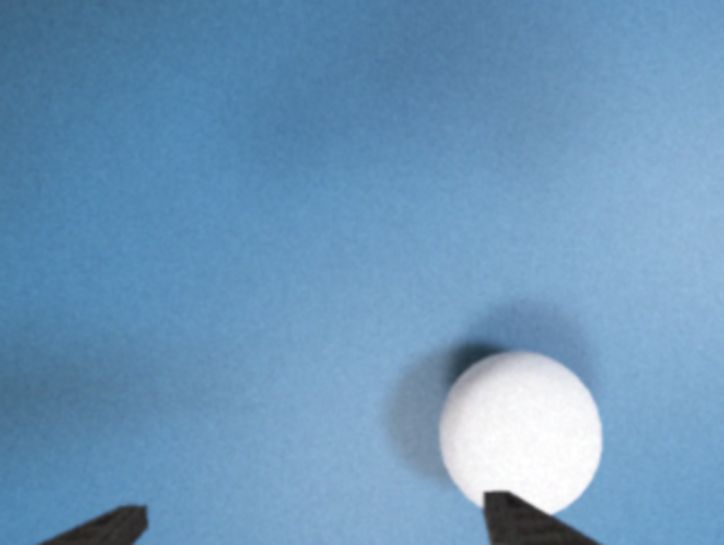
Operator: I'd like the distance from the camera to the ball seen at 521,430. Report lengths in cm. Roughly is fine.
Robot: Its depth is about 25 cm.
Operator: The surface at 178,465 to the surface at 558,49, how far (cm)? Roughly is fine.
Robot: The distance is about 26 cm.
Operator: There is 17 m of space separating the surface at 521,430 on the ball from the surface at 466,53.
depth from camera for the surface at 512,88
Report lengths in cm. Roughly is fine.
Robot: About 30 cm.
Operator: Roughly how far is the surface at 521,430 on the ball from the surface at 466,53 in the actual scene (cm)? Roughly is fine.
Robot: Roughly 17 cm. The 17 m figure must have the wrong number or unit.
